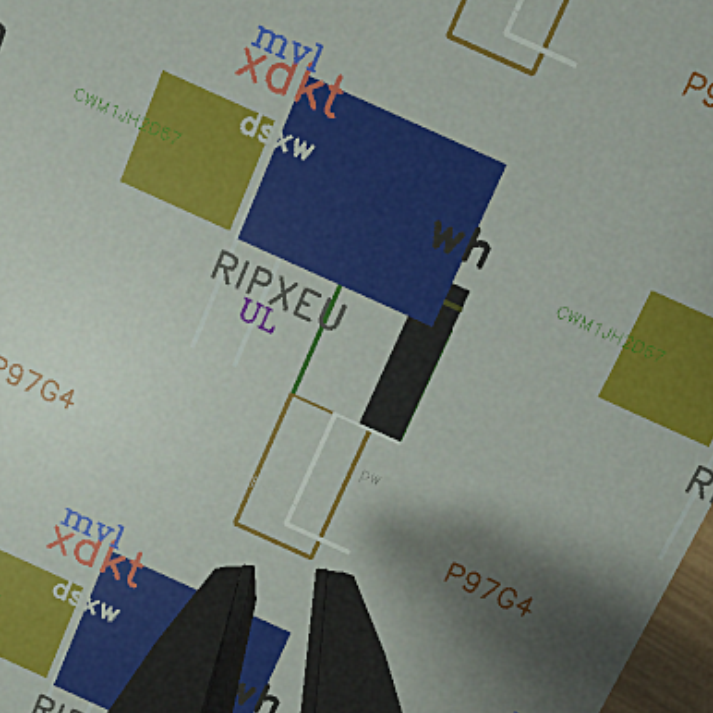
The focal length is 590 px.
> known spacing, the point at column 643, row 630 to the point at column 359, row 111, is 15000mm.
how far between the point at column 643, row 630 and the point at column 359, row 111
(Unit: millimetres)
That 15000mm doesn't fit this picture. I'd estimate 136mm.
